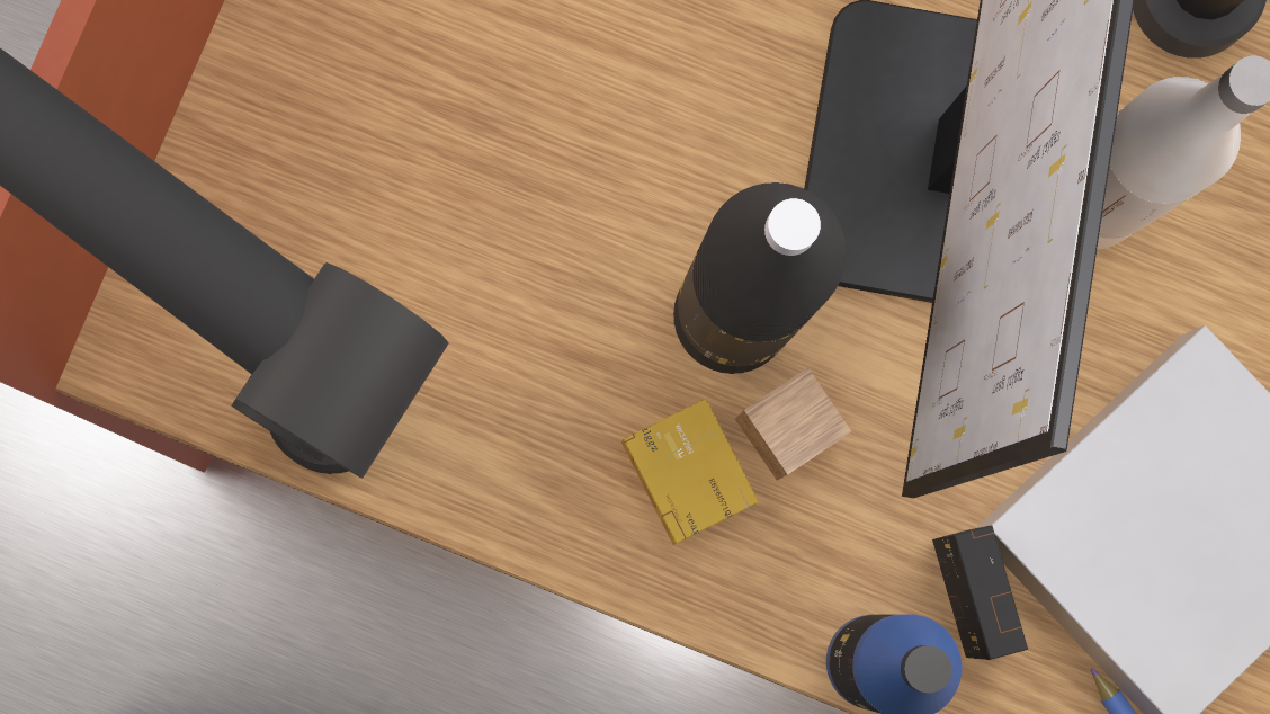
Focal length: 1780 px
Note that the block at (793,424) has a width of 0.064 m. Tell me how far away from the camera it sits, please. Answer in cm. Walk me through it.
True span = 6.4 cm (as stated)
Edges: (755, 449), (829, 399)
Apparent span = √((829 - 755)² + (449 - 399)²) = 89 px
Depth = focal length × true span / apparent span = 1780 × 6.4 / 89 = 128.0 cm
